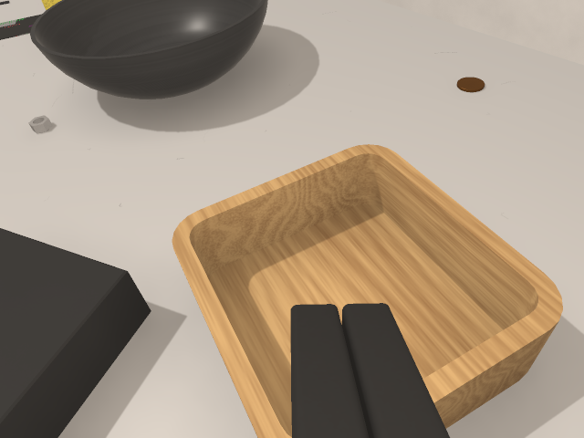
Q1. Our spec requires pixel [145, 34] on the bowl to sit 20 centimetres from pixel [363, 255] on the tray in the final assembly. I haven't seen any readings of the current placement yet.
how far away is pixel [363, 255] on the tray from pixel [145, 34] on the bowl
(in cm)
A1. 31.7 centimetres

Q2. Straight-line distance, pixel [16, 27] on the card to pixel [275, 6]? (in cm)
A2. 29.1 centimetres

